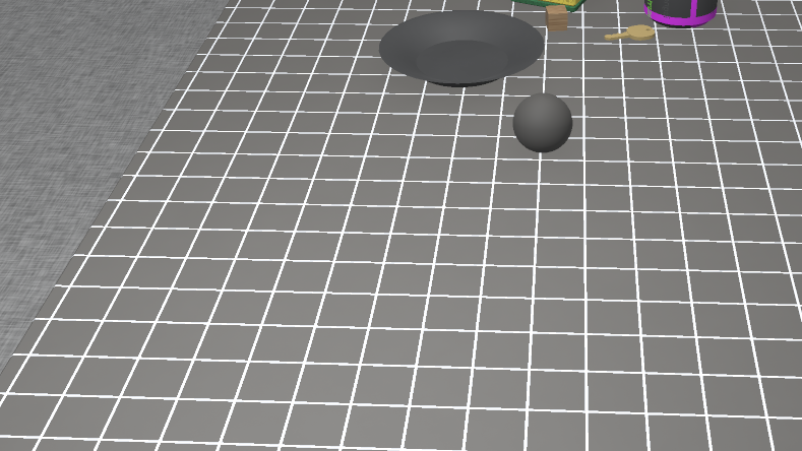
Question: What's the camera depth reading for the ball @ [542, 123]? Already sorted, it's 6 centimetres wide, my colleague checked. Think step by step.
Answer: Real size ≈ 6.0 cm (your figure)
Edges: (521, 102), (563, 143)
Size in the image = √((563 - 521)² + (143 - 102)²) = 59 px
Focal length ≈ 1200 px
Distance from the camera = focal length · real size / size in the image = 1200 · 6.0 / 59 = 122.0 cm
